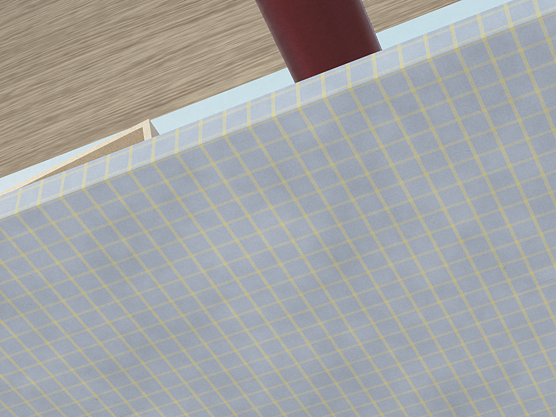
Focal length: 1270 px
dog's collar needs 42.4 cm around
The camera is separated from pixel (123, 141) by 155.1 cm.
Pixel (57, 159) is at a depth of 180 cm.
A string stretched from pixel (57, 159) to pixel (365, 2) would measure 169.1 cm.
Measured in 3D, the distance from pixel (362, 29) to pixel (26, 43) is 310 cm.
